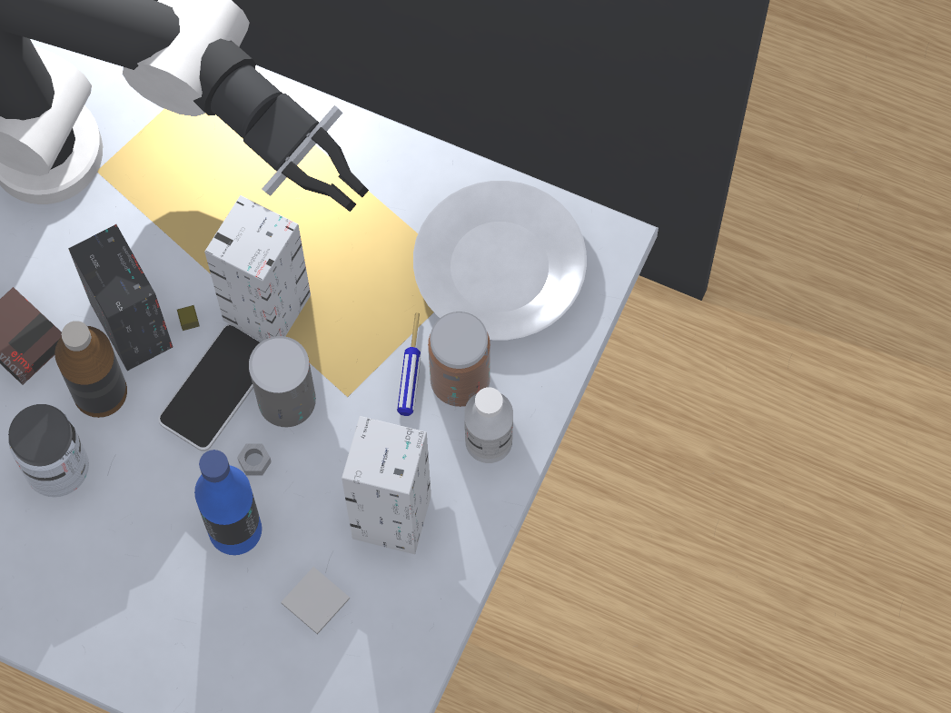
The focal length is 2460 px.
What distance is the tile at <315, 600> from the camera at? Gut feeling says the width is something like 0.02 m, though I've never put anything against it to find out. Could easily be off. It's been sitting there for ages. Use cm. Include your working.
Actual size ≈ 5.3 cm
Endpoints: (297, 584), (333, 616)
Apparent size = √((333 − 297)² + (616 − 584)²) = 48 px
Distance from the camera = focal length × actual size / apparent size = 2460 × 5.3 / 48 = 271.6 cm
